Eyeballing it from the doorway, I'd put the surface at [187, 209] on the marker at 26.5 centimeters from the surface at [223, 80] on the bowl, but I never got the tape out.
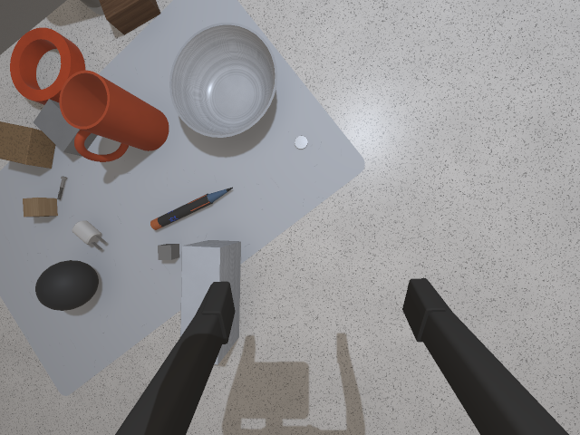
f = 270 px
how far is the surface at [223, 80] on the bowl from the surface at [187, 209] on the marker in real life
I get 19.2 centimeters.
